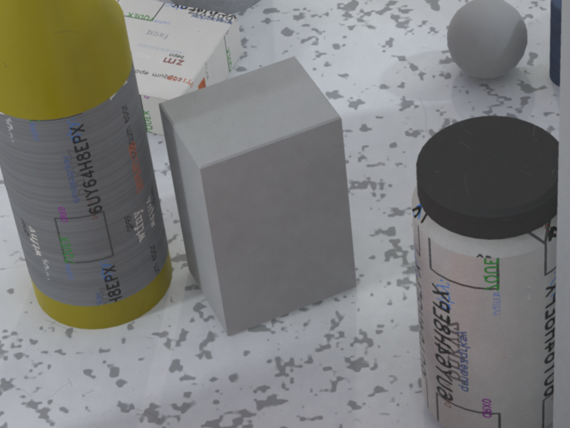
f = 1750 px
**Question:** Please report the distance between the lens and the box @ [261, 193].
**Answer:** 72 centimeters

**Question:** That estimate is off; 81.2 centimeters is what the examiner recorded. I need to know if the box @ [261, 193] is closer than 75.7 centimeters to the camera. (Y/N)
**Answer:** N

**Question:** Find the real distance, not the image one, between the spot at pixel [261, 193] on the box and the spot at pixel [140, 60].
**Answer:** 20.1 centimeters

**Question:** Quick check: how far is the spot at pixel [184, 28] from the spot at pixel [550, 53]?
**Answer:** 20.7 centimeters

